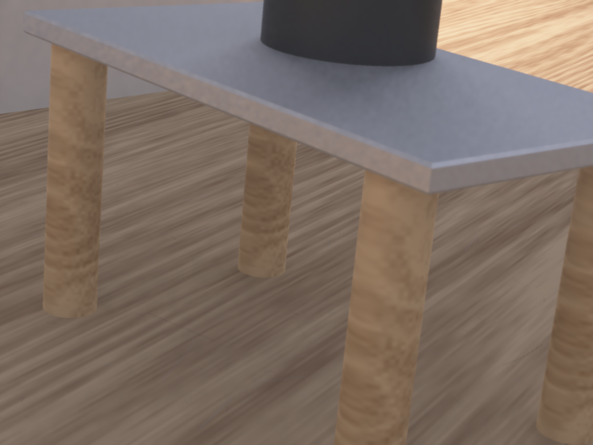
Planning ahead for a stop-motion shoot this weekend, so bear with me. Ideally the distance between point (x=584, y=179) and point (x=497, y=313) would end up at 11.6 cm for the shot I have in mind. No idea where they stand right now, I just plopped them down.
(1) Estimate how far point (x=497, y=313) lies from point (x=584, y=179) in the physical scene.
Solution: 13.2 cm
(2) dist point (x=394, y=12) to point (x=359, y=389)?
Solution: 13.1 cm
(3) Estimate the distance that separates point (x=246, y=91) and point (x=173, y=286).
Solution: 16 cm
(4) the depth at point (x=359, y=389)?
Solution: 34.3 cm
